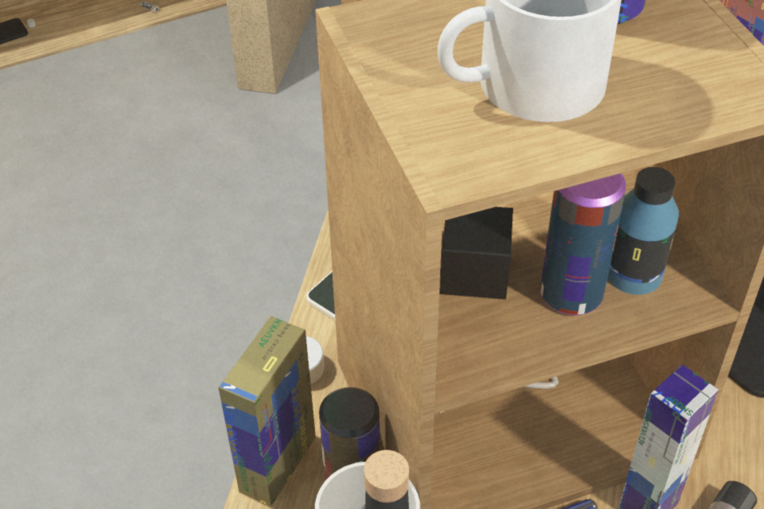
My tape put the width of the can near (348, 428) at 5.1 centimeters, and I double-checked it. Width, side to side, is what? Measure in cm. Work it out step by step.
Real size ≈ 5.1 cm (as stated)
No estimate is needed, so the answer is 5.1 cm.
